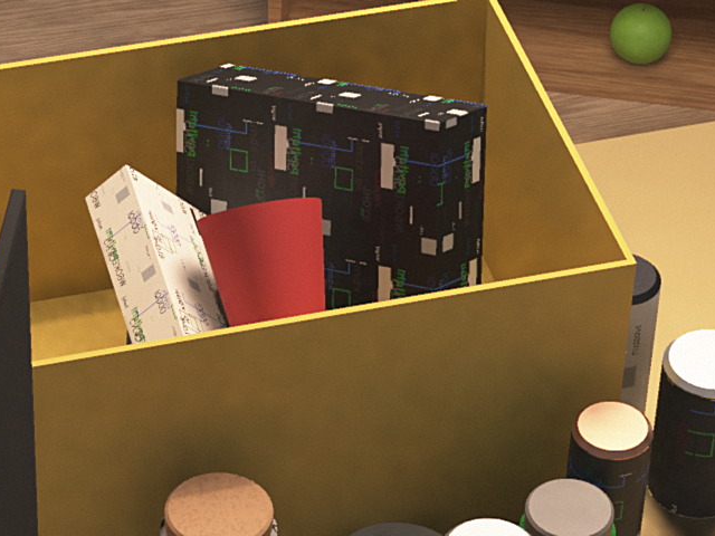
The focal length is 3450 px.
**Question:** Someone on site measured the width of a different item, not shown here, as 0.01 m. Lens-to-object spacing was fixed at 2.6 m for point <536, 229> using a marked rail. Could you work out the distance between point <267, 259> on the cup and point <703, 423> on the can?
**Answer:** 0.35 m.

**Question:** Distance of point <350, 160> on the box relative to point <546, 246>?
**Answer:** 0.2 m.

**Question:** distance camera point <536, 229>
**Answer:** 2.6 m.

